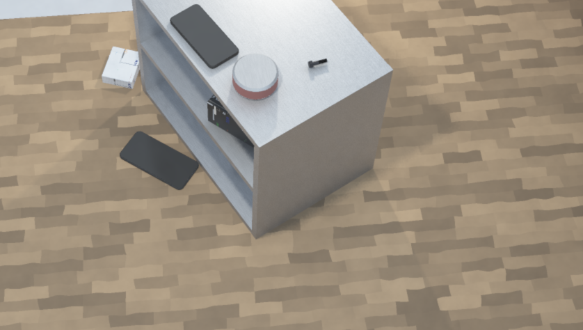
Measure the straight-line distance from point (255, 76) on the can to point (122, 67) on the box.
0.55 m
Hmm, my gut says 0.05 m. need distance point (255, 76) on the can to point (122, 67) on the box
0.55 m
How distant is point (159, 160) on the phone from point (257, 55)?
0.45 m
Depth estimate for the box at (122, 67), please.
2.6 m
